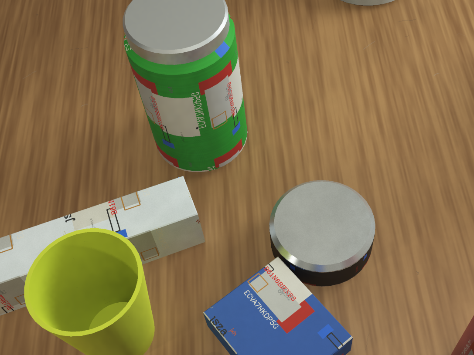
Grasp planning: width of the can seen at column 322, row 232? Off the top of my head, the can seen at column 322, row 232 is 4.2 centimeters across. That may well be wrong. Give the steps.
Distance ~ 50.4 cm
Edge pixels: (270, 236), (374, 230)
Size in the image = sqrt((374 - 270)**2 + (236 - 230)**2) = 104 px
Focal length ~ 640 px
Real size = distance * size in the image / focal length = 50.4 * 104 / 640 = 8.2 cm
